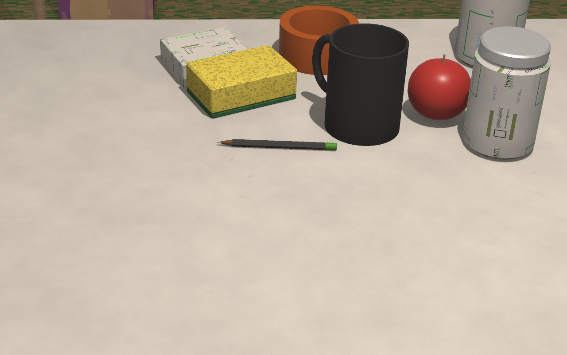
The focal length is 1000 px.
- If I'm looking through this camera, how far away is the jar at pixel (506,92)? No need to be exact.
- Around 103 cm.
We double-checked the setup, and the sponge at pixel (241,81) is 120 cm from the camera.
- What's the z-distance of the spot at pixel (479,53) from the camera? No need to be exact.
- The depth is 111 cm.
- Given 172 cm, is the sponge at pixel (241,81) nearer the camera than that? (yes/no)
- yes
